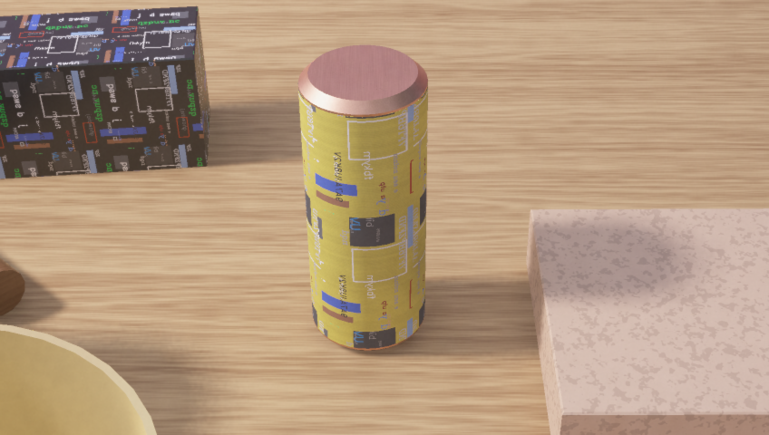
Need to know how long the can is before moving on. My estimate is 13.8 centimetres.
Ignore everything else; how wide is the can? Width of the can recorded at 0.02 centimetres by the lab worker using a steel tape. That 0.02 centimetres doesn't fit this picture. I'd estimate 5.1 centimetres.
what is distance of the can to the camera Maybe 48 centimetres.
